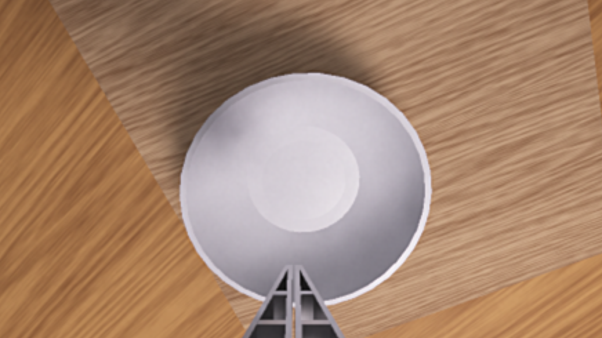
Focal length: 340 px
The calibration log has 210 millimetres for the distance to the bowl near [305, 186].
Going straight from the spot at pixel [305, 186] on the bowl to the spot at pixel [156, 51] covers 113 millimetres.
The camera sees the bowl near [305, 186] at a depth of 210 millimetres.
